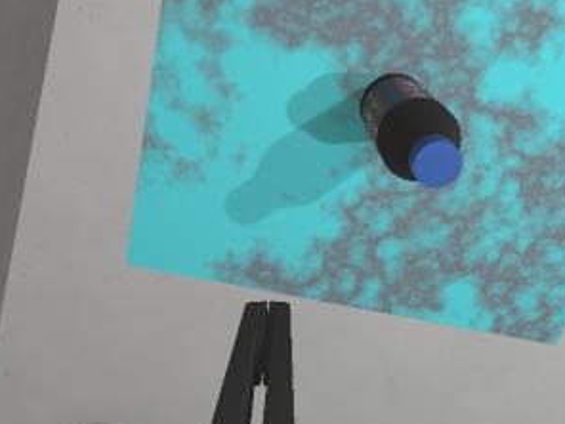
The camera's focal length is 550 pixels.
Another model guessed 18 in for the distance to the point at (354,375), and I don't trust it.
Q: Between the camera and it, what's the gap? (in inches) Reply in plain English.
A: 22.7 in, roughly.
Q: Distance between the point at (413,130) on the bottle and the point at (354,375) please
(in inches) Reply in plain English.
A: Straight line: 12.8 in.
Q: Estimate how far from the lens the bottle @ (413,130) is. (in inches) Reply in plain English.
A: 13.5 in or so.
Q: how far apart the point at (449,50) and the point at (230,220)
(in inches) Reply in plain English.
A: Approximately 9.3 in.
